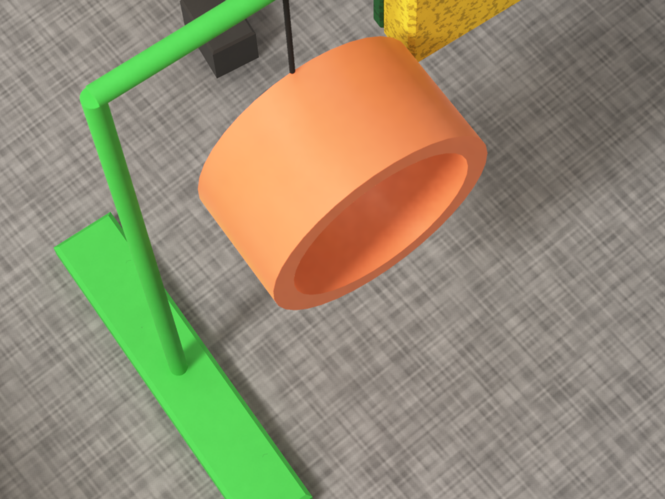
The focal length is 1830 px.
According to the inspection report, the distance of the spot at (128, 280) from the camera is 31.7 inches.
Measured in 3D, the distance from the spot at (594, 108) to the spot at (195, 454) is 9.6 inches.
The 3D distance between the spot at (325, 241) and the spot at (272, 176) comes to 2.9 inches.
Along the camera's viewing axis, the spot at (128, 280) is 31.7 inches out.
